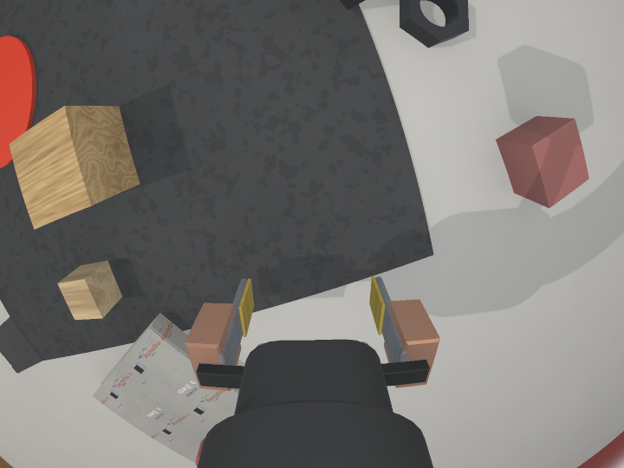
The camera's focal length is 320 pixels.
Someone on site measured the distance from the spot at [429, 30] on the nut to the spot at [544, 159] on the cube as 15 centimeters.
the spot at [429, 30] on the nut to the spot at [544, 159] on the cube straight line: 15 centimeters
